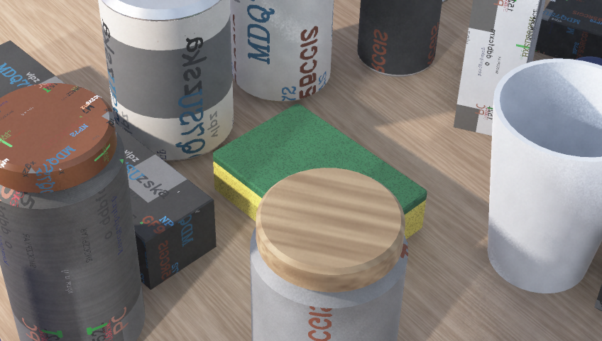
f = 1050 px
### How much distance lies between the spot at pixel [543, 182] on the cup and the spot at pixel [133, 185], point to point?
21.6 cm

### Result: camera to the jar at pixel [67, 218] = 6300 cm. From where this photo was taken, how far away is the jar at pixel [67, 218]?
6300 cm can't be right. It looks like about 44.6 cm.

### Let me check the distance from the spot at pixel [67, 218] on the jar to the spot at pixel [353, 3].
37.7 cm

